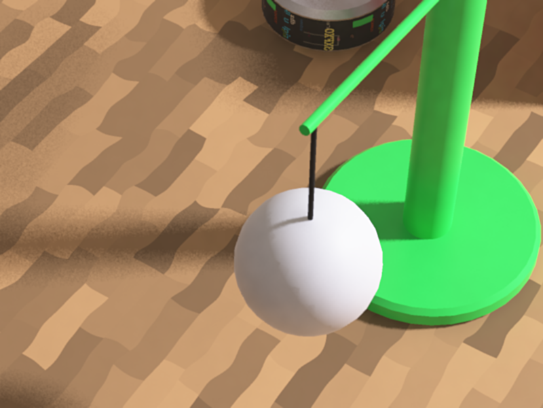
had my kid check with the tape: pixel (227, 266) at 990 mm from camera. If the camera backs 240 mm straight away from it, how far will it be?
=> 1230 mm.
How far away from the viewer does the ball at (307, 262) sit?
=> Roughly 764 mm.
